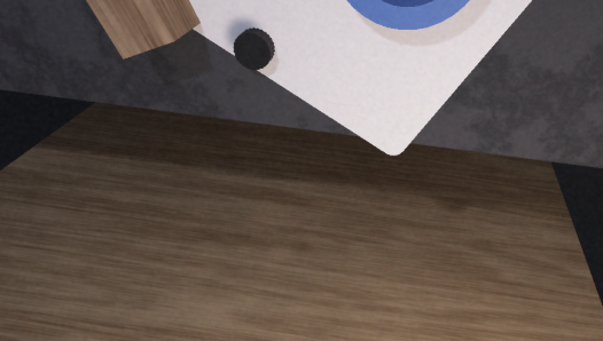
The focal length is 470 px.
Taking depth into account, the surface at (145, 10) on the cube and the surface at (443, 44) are 8.3 in apart.
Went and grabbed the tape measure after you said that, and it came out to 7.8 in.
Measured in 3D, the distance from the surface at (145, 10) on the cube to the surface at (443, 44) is 7.8 in.
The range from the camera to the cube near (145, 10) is 12.8 in.
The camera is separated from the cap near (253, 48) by 13.9 in.
